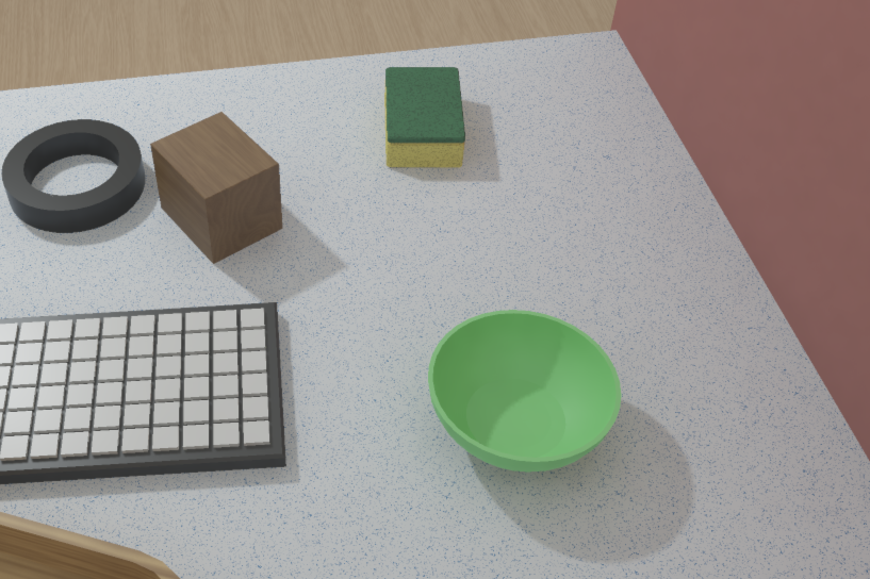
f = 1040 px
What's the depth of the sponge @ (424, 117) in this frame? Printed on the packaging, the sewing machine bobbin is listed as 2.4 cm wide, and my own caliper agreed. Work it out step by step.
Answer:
Actual size ≈ 6.2 cm
Endpoints: (384, 117), (462, 117)
Size in the image = 462 - 384 = 78 px
Distance = focal length * actual size / size in the image = 1040 * 6.2 / 78 = 82.7 cm
